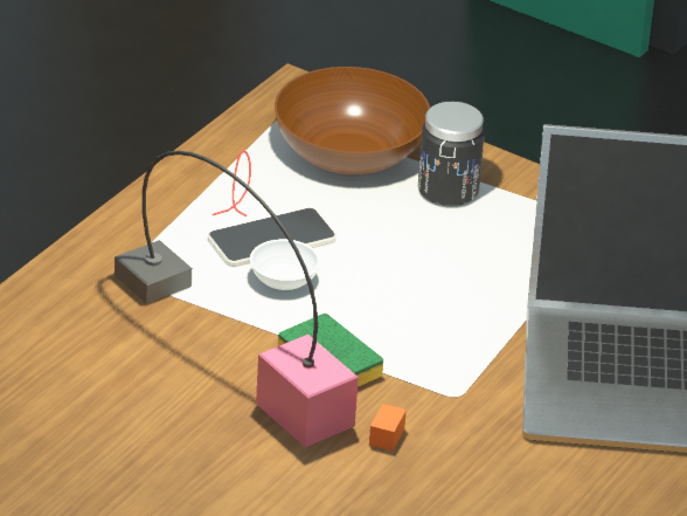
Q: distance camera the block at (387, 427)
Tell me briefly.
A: Maybe 3.95 meters.
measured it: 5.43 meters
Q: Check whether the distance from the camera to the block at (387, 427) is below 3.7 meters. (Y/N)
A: N
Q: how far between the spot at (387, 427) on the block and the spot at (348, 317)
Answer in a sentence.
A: I get 0.33 meters.
